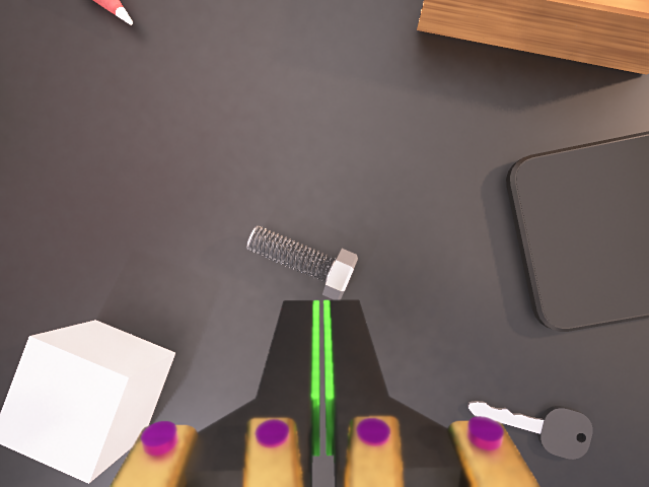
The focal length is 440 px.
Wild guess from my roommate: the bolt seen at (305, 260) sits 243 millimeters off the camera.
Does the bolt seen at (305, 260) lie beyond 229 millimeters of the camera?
No
